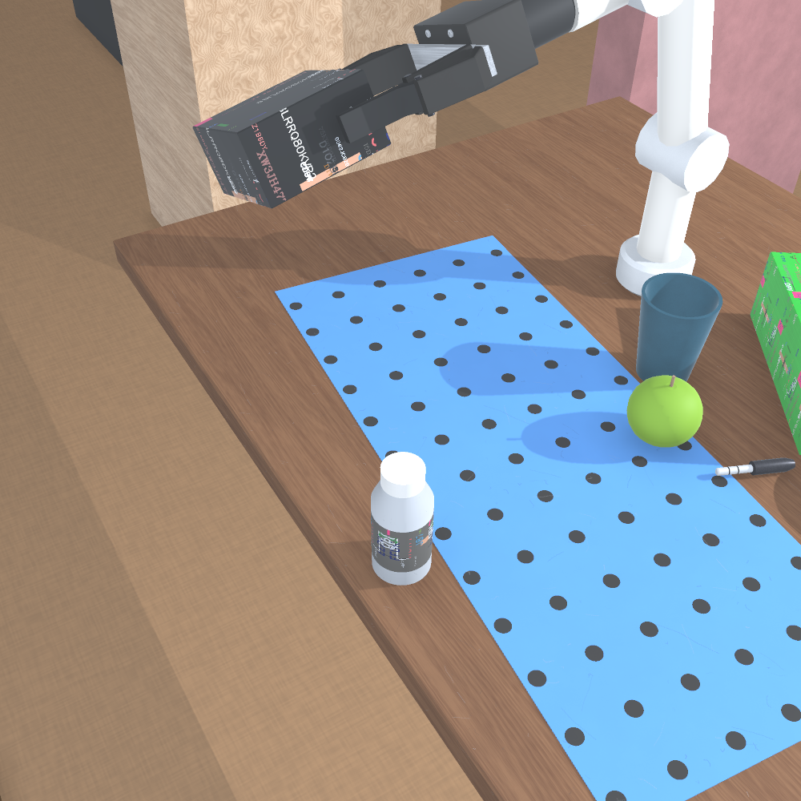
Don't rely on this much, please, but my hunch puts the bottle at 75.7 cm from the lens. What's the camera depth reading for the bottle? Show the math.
Real size ≈ 4.2 cm
Edge pixels: (371, 518), (432, 518)
Size in the image = 432 - 371 = 61 px
Focal length ≈ 940 px
Distance from the camera = focal length * real size / size in the image = 940 * 4.2 / 61 = 64.7 cm
